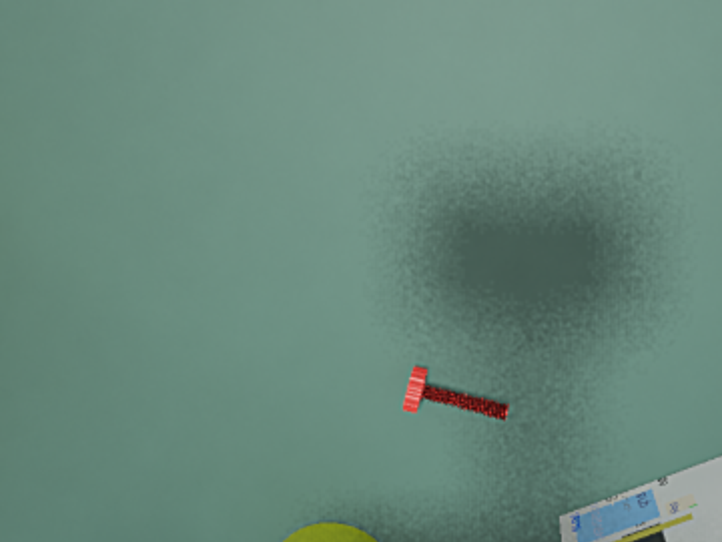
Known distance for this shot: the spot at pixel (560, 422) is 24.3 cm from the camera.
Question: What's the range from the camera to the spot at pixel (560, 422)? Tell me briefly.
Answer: That's 24.3 cm.

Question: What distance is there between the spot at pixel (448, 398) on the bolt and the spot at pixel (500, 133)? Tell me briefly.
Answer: It comes to 7.3 cm.

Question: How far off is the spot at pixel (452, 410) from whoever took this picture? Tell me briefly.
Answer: Depth: 24.8 cm.

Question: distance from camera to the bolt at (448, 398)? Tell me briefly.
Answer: 23.9 cm from the camera.

